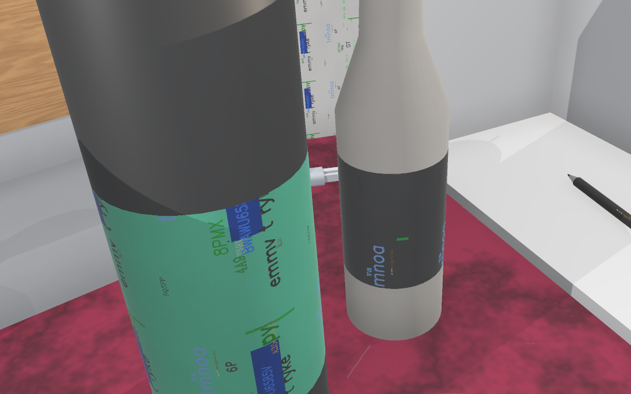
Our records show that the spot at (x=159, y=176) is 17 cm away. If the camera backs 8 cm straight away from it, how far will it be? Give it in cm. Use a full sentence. It works out to 25 cm.
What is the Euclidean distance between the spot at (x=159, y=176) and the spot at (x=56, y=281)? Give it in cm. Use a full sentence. From the spot at (x=159, y=176) to the spot at (x=56, y=281) it is 19 cm.
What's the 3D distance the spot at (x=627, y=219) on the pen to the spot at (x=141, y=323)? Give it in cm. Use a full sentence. The segment joining the spot at (x=627, y=219) on the pen and the spot at (x=141, y=323) has a length of 26 cm.
